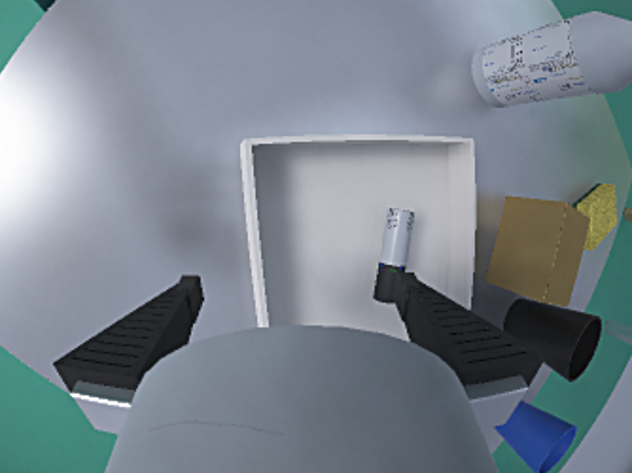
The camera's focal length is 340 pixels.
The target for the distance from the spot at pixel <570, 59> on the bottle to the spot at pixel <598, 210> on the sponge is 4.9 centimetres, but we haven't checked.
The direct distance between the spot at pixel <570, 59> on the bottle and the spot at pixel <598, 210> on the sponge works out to 26.2 centimetres.
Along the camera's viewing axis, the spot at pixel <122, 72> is 18.1 centimetres out.
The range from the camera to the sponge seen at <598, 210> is 32.8 centimetres.
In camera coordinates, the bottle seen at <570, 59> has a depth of 16.8 centimetres.
